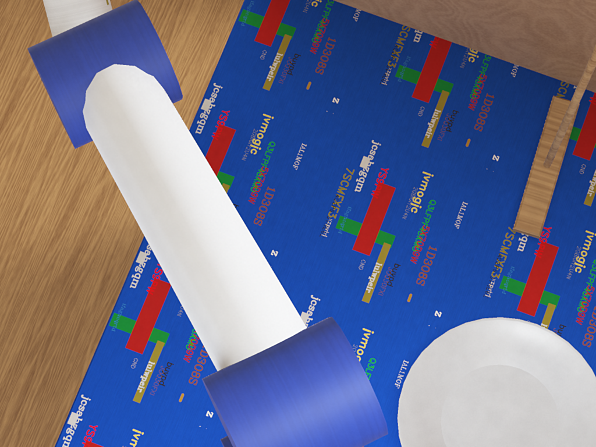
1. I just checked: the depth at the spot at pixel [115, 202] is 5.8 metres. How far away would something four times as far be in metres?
23.2 metres
